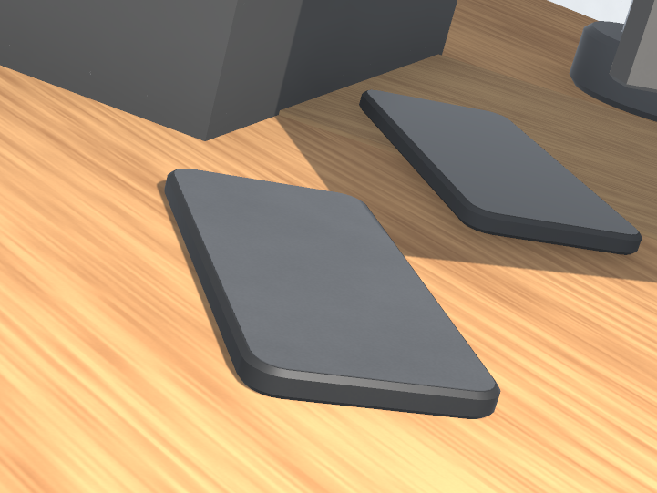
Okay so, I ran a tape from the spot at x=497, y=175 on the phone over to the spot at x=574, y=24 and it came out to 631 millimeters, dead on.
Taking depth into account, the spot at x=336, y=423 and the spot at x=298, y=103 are 349 millimeters apart.
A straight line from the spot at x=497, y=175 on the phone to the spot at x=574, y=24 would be 631 millimeters long.
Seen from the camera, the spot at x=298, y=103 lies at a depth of 737 millimeters.
